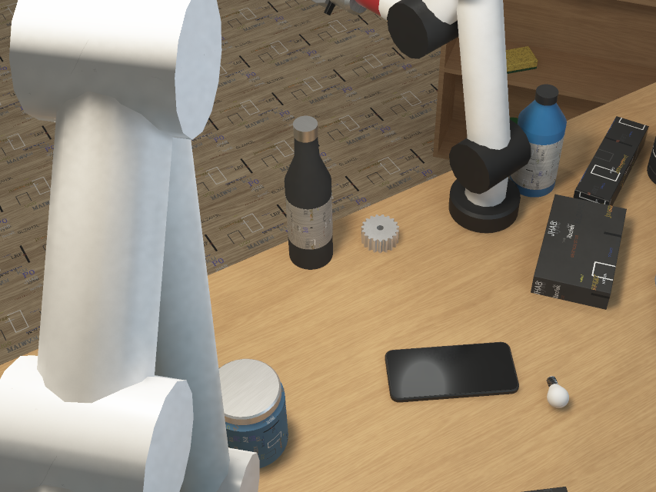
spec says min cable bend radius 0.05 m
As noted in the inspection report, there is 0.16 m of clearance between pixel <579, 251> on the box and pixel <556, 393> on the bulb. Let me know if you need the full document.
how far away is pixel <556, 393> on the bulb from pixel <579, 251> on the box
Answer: 0.16 m
